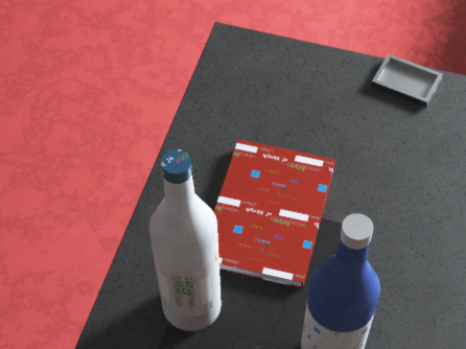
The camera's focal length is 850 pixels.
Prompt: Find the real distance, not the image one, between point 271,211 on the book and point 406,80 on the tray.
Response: ~0.33 m

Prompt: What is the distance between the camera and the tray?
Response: ~1.29 m

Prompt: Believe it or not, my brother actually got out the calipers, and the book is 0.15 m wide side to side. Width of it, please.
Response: 0.15 m

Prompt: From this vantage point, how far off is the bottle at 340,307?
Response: ~0.94 m

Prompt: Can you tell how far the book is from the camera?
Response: ~1.23 m

